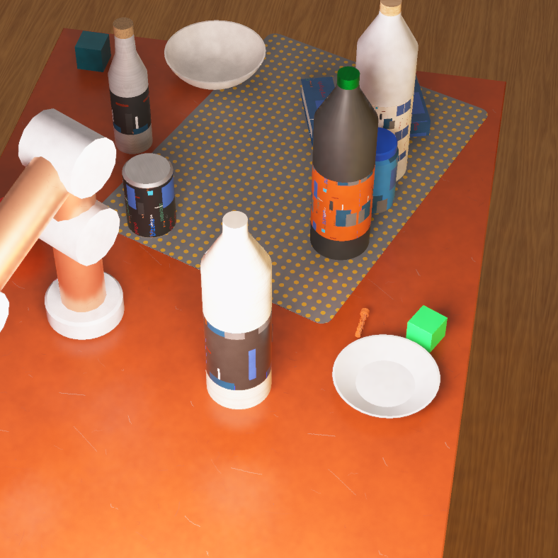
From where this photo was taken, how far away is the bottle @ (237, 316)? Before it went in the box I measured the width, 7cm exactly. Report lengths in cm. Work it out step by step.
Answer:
Physical size = 7.0 cm (your figure)
Edge pixels: (202, 310), (271, 310)
Size in the image = 271 - 202 = 69 px
Focal length ~ 1400 px
Depth = focal length * physical size / size in the image = 1400 * 7.0 / 69 = 142.0 cm
